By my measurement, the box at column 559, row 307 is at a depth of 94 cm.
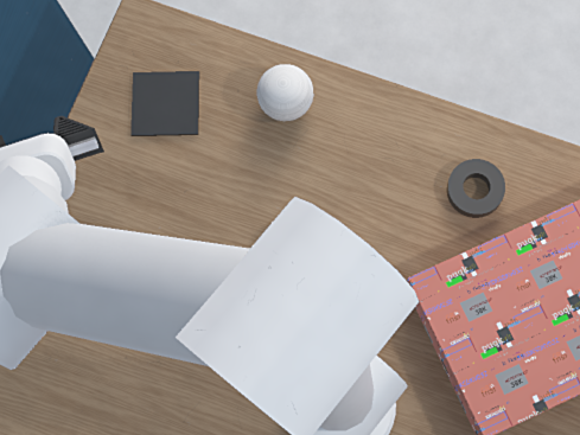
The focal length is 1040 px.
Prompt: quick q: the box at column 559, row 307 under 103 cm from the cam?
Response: yep

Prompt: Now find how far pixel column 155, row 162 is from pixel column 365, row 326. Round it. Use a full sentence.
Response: Pixel column 365, row 326 and pixel column 155, row 162 are 62 cm apart.

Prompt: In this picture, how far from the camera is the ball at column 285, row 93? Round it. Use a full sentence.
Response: Seen from the camera, the ball at column 285, row 93 lies at a depth of 100 cm.

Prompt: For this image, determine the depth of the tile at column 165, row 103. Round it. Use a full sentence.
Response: The tile at column 165, row 103 is at a depth of 106 cm.

